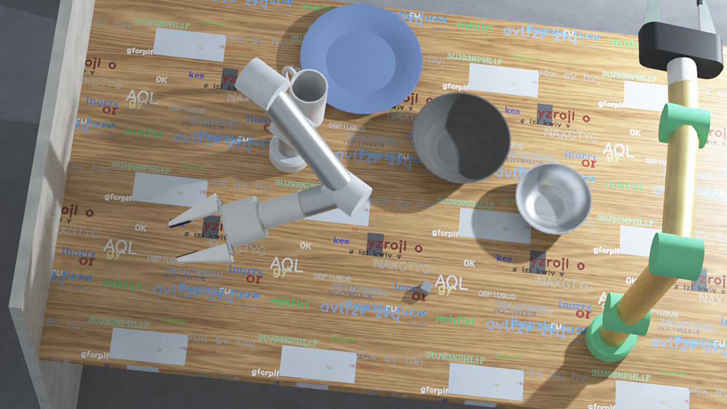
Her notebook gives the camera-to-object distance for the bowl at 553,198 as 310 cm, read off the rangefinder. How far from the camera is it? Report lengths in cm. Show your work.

Distance ≈ 310.0 cm (as stated)
There's nothing to calculate: the depth is 310.0 cm.
